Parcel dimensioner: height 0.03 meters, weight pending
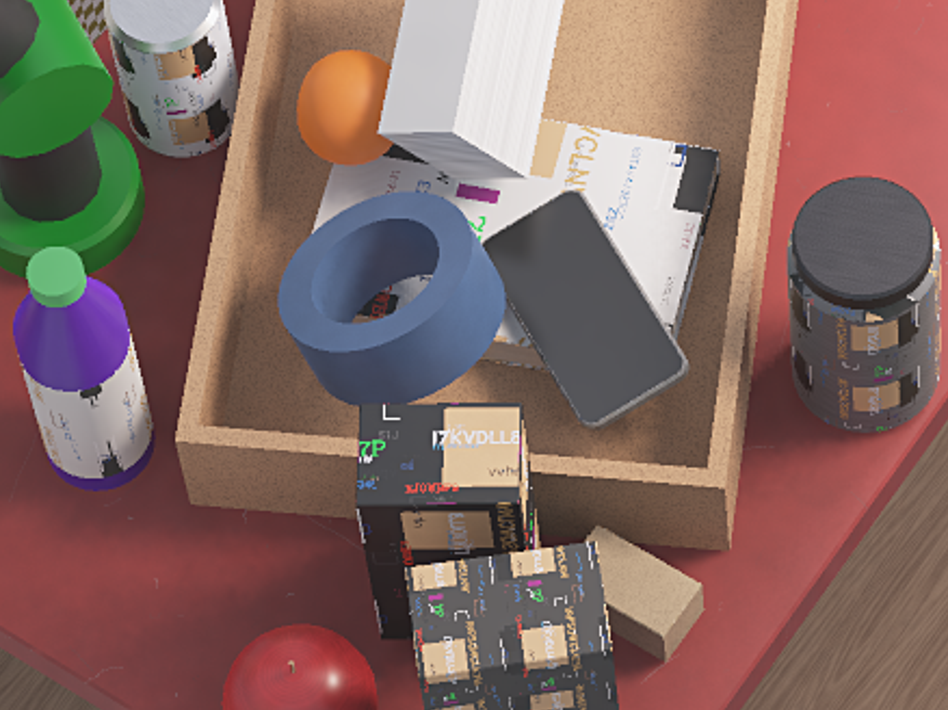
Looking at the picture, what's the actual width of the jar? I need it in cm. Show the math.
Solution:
Distance from the camera ≈ 307.1 cm
Edge pixels: (789, 306), (939, 302)
Apparent size = √((939 - 789)² + (306 - 302)²) = 150 px
Focal length ≈ 5710 px
Real size = distance from the camera × apparent size / focal length = 307.1 × 150 / 5710 = 8.1 cm
